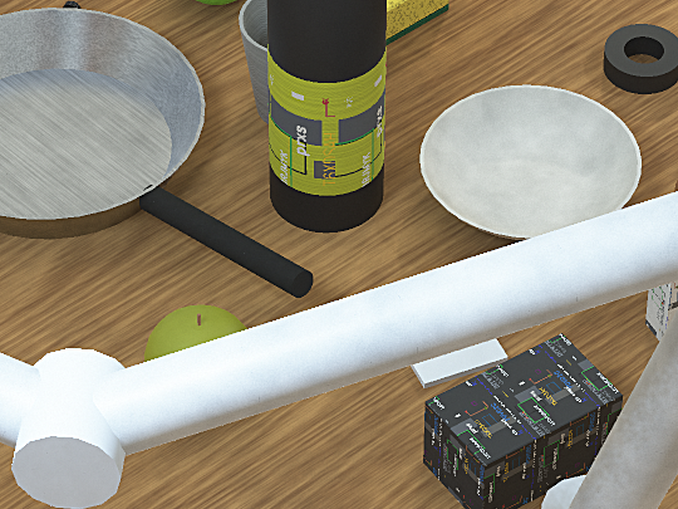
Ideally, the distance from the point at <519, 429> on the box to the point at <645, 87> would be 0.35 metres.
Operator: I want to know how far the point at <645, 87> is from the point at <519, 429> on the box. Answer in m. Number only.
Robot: 0.44
